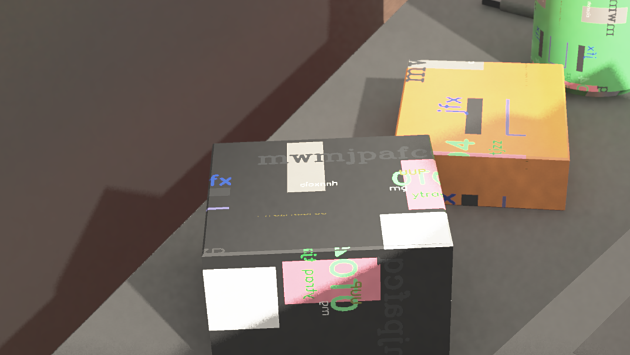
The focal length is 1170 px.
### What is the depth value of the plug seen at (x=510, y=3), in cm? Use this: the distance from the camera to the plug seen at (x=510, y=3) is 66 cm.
66 cm

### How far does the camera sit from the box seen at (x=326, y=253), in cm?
approximately 39 cm

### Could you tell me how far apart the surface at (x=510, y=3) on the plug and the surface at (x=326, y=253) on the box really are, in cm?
approximately 31.5 cm

